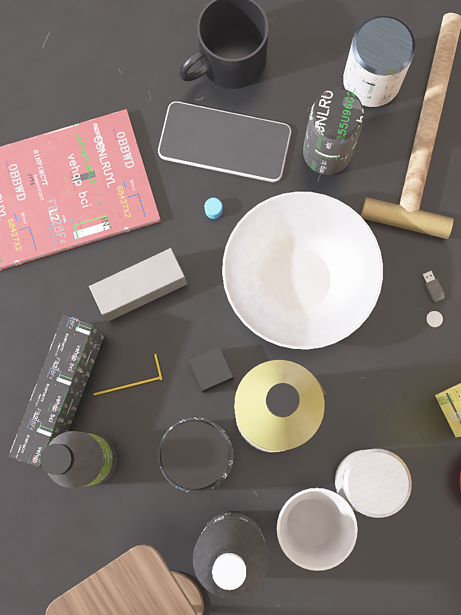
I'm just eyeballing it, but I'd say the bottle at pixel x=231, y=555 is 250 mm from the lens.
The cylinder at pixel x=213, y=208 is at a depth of 1184 mm.
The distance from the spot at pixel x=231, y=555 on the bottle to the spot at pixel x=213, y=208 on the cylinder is 482 mm.
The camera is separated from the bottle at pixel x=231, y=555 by 844 mm.
